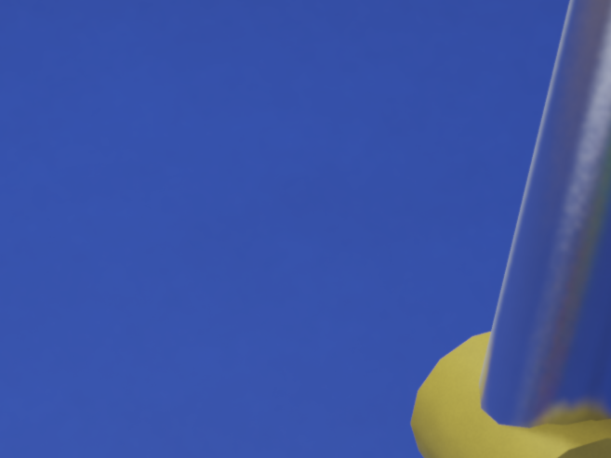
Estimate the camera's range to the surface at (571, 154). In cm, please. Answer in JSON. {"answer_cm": 43.3}
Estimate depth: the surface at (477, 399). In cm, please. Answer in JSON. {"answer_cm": 48.7}
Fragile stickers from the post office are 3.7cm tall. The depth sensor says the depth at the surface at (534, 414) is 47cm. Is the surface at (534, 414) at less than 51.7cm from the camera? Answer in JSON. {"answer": true}
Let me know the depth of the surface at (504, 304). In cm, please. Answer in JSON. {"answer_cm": 47.2}
